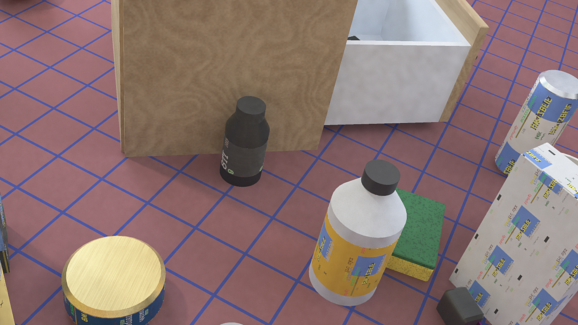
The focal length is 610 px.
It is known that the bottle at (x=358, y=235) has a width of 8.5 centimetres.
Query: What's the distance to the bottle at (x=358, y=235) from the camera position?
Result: The depth is 67.1 centimetres.
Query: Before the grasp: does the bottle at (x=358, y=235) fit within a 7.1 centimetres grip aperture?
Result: No
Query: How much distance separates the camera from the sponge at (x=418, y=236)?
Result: 81.5 centimetres.
